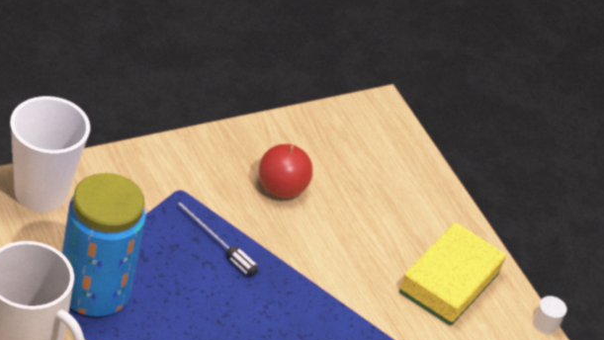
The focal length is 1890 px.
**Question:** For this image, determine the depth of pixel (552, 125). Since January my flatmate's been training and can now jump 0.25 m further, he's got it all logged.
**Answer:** Its depth is about 3.5 m.

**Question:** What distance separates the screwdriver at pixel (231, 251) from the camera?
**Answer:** It's 2 m away.

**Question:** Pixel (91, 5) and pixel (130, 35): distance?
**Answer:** Straight line: 0.1 m.

